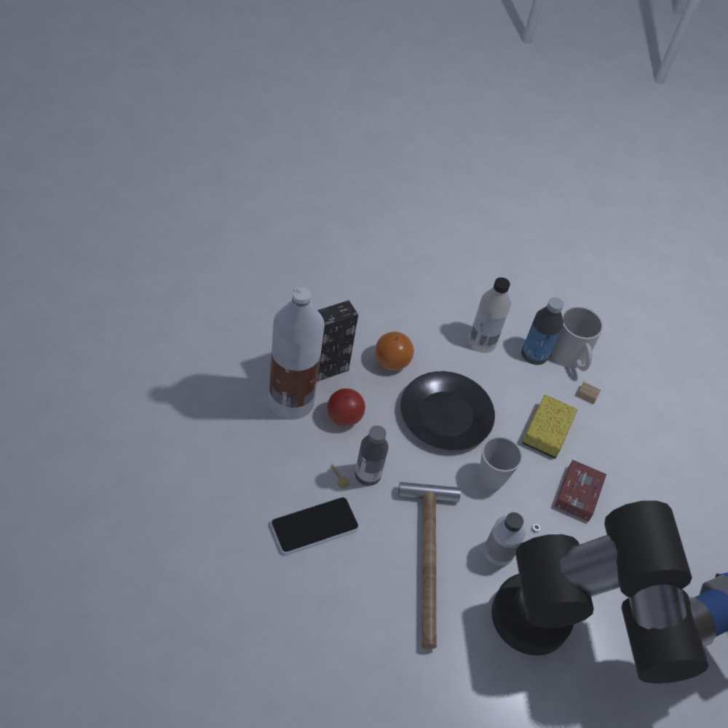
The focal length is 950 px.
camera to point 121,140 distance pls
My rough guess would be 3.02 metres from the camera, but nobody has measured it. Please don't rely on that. About 2.21 metres
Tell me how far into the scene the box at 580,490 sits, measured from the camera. About 1.74 metres
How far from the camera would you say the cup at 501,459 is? About 1.76 metres
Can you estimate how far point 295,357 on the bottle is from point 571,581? About 0.59 metres
